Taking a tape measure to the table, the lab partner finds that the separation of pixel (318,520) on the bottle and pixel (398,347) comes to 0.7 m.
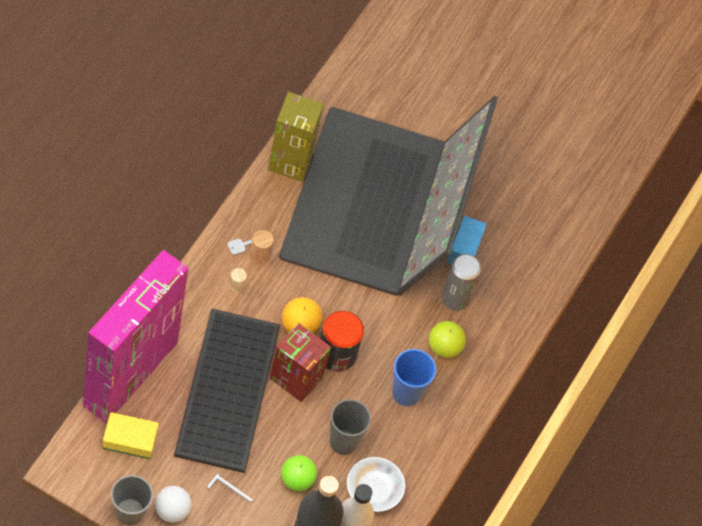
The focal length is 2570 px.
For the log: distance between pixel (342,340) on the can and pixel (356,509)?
0.5 m
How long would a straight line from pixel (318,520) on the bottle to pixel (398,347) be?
0.7 m
